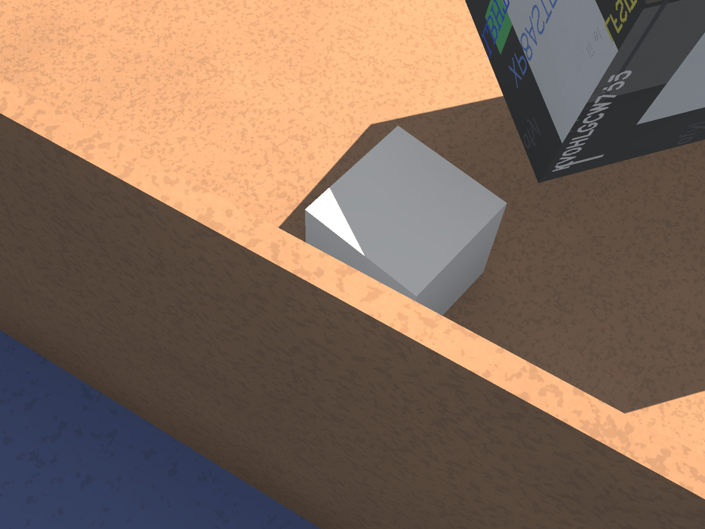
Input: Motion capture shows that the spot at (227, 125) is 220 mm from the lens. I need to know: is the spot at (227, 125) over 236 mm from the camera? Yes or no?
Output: no
